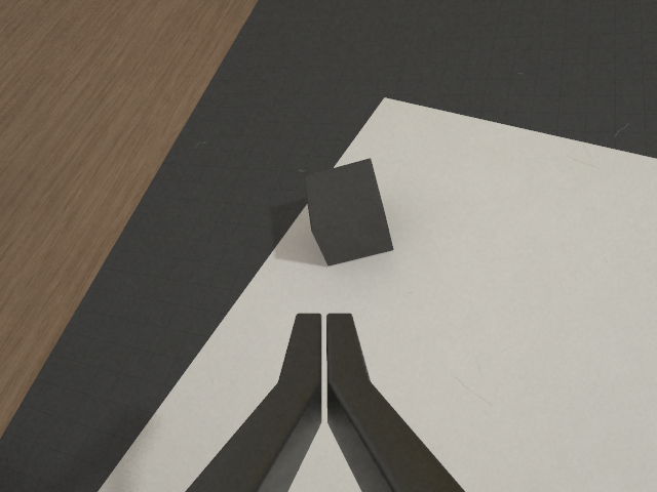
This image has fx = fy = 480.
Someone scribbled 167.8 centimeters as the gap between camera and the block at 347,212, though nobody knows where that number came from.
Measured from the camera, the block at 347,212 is 26.4 centimeters away.
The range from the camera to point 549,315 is 24.9 centimeters.
